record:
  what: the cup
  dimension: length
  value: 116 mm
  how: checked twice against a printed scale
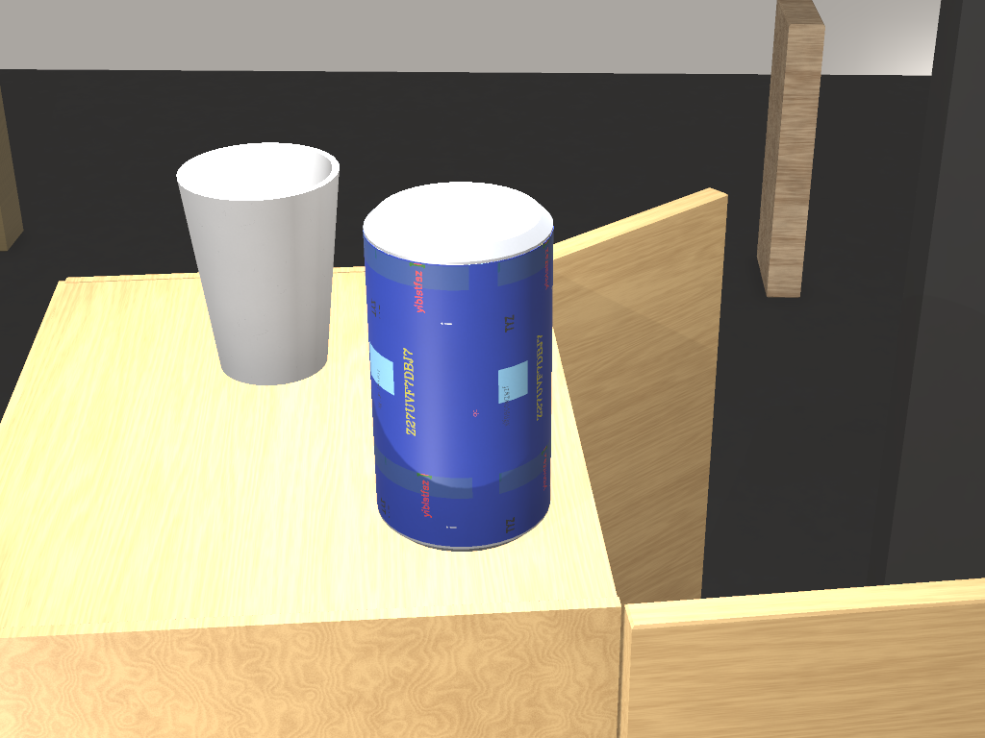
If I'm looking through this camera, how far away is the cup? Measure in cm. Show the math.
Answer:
True size ~ 11.6 cm (your figure)
Endpoints: (251, 143), (306, 378)
Size in the image = sqrt((306 - 251)**2 + (378 - 143)**2) = 241 px
Focal length ~ 1560 px
Distance from the camera = focal length * true size / size in the image = 1560 * 11.6 / 241 = 75.1 cm
